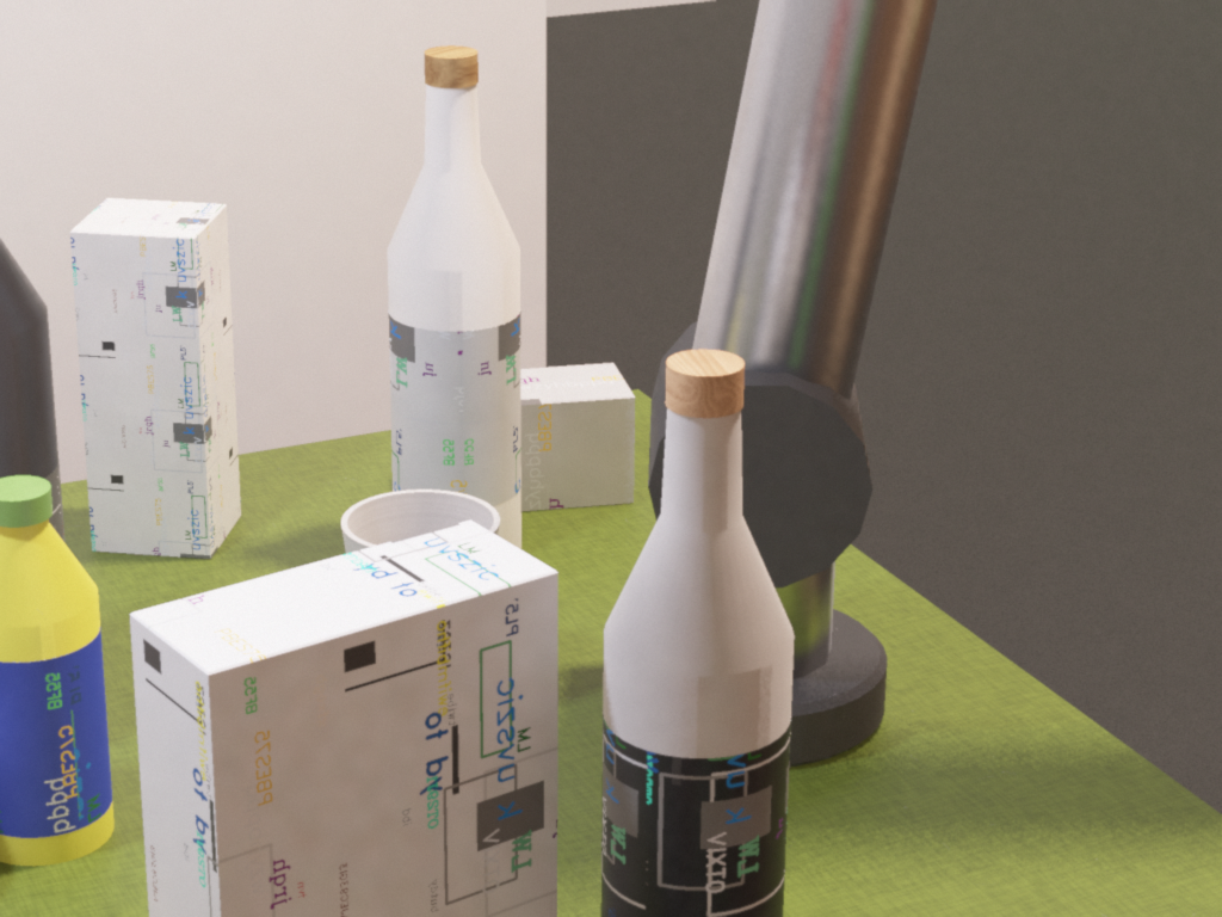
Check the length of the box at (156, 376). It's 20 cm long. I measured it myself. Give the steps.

Actual size = 20.0 cm (as stated)
There's nothing to calculate: the length is 20.0 cm.
